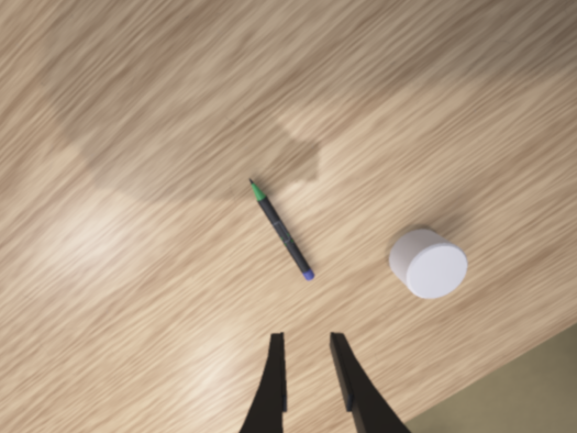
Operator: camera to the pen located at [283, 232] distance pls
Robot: 20.1 cm.
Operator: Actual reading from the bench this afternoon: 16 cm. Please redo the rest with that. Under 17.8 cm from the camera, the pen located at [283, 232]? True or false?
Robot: True.
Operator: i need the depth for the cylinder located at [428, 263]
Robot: 15.9 cm.
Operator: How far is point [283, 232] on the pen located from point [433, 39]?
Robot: 11.9 cm.
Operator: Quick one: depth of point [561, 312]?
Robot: 21.5 cm.
